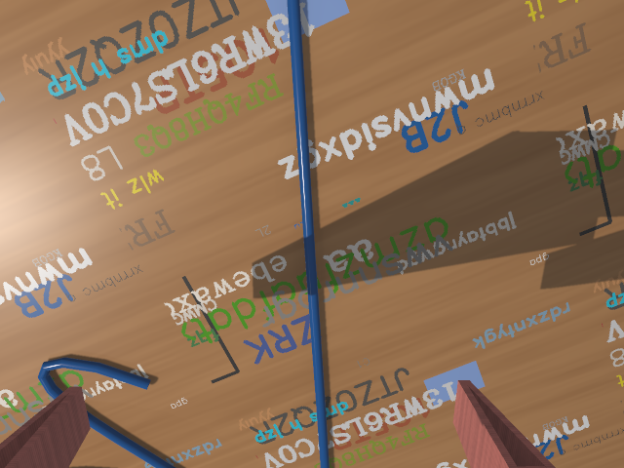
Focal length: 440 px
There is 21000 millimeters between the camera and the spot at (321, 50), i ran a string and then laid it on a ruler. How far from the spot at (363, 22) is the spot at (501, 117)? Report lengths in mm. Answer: About 56 millimeters, straight-line.
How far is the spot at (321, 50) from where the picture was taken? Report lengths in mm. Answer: 21000 millimeters can't be right. It looks like about 140 millimeters.
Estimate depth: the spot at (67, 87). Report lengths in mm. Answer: It's about 140 millimeters away.
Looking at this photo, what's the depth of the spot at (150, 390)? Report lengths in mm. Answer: 176 millimeters.
